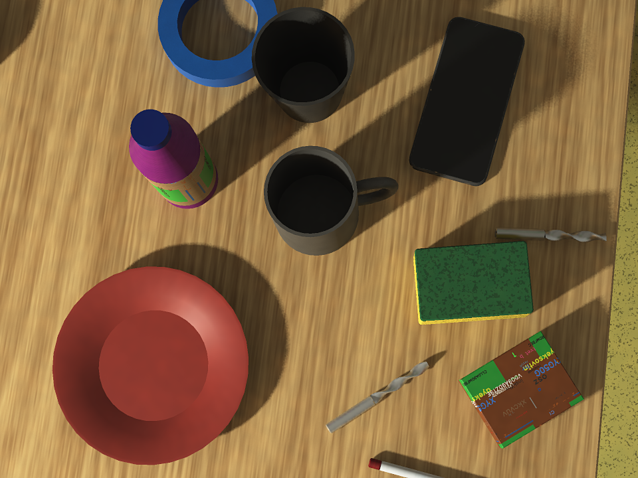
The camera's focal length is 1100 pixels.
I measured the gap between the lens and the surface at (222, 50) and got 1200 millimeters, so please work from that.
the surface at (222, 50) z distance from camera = 1200 millimeters.
